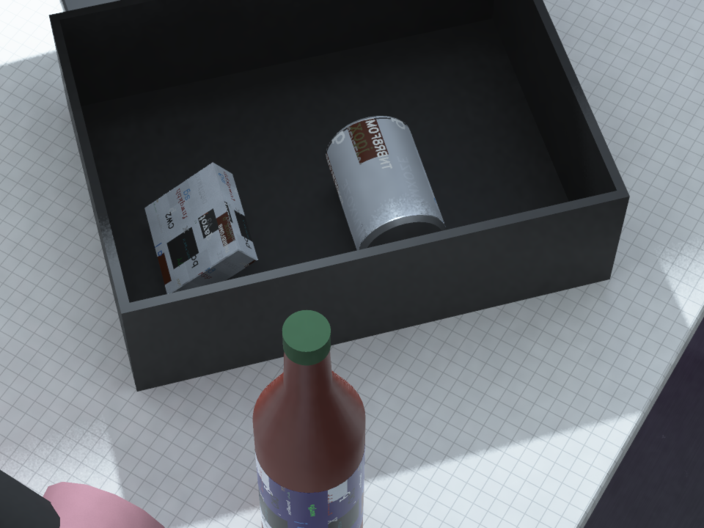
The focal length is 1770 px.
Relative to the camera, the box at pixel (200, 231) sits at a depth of 1.43 m.
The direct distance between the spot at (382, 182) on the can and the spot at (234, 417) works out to 0.22 m.
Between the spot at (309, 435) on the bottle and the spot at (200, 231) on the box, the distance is 0.33 m.
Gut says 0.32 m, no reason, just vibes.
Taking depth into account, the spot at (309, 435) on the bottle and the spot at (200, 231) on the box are 0.33 m apart.
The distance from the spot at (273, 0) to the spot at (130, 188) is 0.2 m.
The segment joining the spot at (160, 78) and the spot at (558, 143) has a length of 0.35 m.
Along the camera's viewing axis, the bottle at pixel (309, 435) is 1.15 m out.
